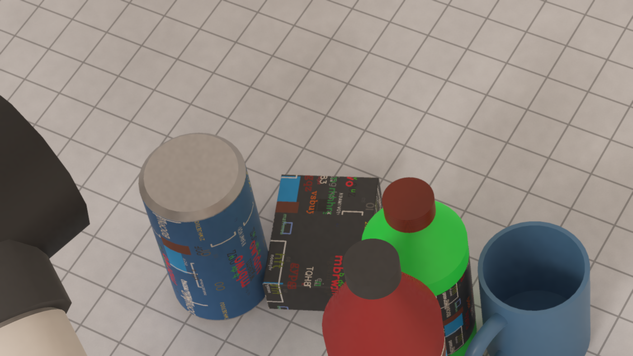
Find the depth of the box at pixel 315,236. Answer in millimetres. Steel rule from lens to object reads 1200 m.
About 1184 millimetres, going by the photo. Is 1200 m a typo?
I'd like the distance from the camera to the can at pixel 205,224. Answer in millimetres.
about 1100 millimetres
